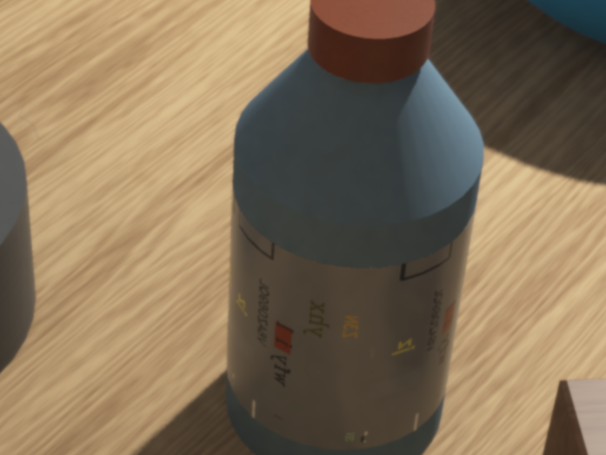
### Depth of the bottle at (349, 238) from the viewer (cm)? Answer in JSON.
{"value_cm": 42.6}

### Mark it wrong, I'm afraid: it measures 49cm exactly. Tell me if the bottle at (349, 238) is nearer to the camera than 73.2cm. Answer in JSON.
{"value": true}

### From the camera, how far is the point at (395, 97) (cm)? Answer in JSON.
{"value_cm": 48.3}

